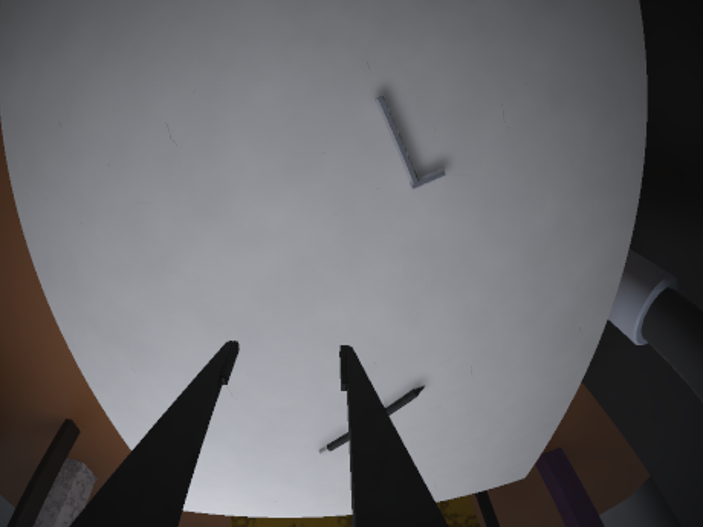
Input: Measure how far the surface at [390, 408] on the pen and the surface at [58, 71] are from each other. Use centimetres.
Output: That's roughly 37.6 cm.
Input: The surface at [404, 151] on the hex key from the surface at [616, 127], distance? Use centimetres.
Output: Looks like 19.2 cm.
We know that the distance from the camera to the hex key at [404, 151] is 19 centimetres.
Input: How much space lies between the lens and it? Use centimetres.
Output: The depth is 19 cm.
